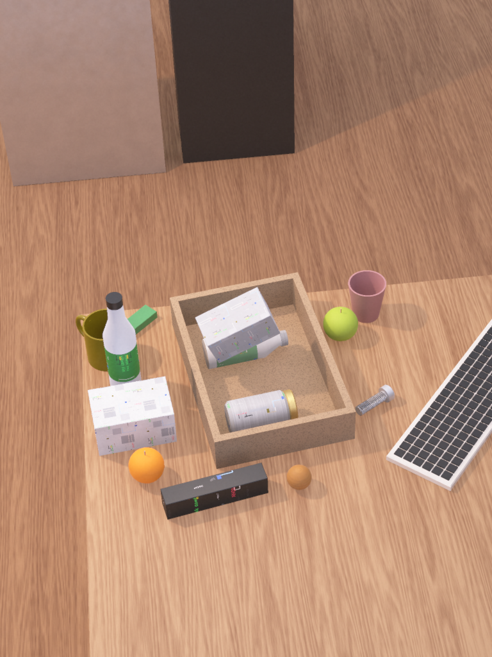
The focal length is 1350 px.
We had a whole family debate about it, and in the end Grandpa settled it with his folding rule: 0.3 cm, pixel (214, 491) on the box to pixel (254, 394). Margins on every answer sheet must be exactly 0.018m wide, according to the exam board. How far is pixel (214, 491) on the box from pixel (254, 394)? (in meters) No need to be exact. Roughly 0.3m. The 0.3 cm figure must have the wrong number or unit.
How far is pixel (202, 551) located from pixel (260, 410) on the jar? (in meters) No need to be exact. 0.3m
